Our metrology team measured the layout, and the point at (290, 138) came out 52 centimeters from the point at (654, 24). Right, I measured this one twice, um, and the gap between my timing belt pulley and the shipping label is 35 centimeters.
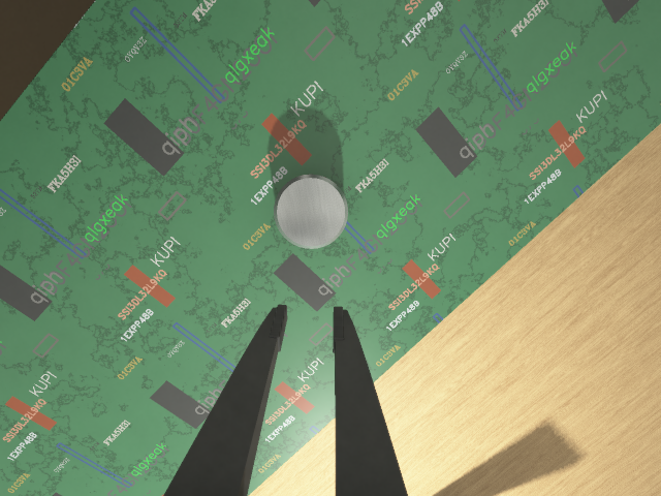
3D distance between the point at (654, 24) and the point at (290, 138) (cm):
52
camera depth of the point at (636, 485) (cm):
158
